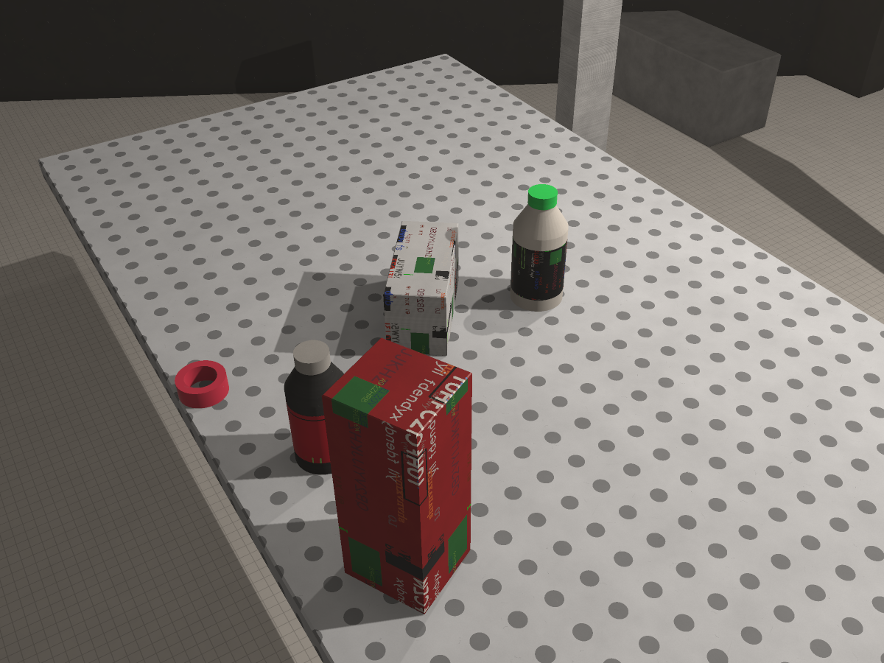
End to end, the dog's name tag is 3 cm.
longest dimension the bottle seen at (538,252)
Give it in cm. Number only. 13.9
